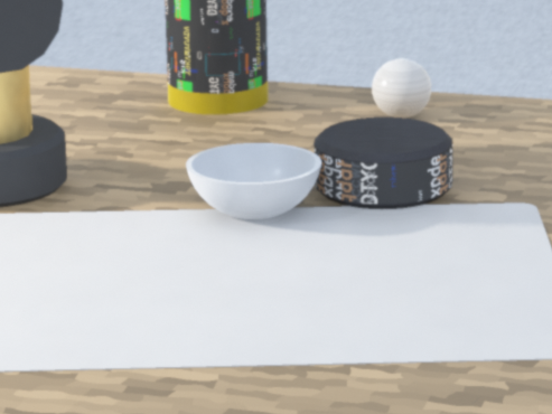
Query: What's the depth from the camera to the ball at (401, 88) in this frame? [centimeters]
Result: About 162.5 cm
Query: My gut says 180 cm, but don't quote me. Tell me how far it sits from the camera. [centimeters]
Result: About 162.5 cm
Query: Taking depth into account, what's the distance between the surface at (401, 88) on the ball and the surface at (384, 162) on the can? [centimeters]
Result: About 18.1 cm
